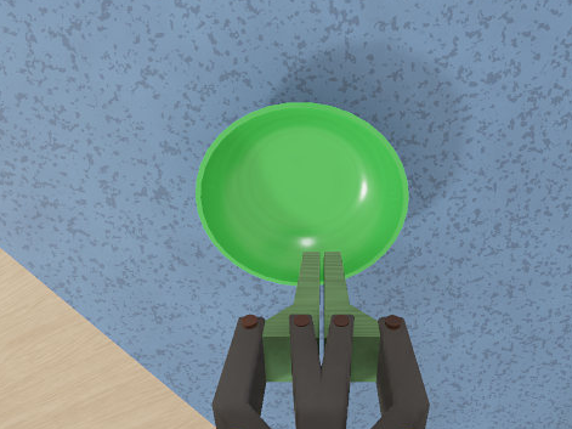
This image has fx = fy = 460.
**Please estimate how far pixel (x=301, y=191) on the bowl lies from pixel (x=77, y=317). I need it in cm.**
About 161.6cm

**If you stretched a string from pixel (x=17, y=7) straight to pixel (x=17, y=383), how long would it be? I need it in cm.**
About 201.9cm

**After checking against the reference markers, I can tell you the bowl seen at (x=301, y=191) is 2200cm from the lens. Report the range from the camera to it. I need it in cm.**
That 2200cm doesn't fit this picture. I'd estimate 30.6cm.

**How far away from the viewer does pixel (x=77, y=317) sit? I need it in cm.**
About 169.5cm

